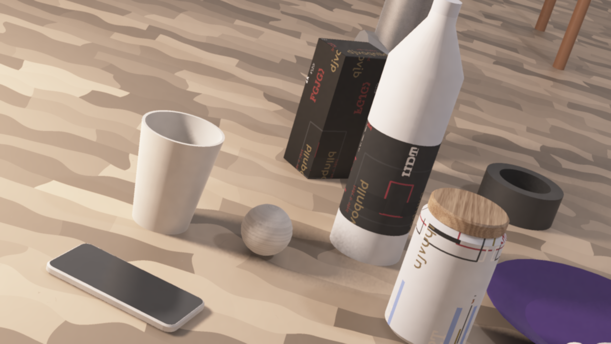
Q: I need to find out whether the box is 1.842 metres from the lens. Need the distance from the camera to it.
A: roughly 1.362 metres
